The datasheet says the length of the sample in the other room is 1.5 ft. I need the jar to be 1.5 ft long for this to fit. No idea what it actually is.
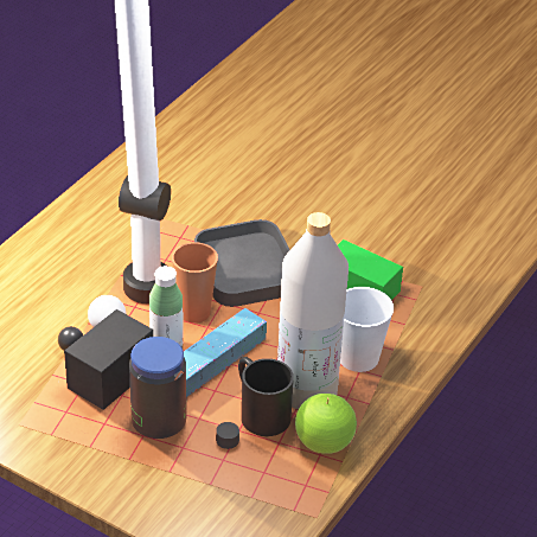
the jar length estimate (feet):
0.5
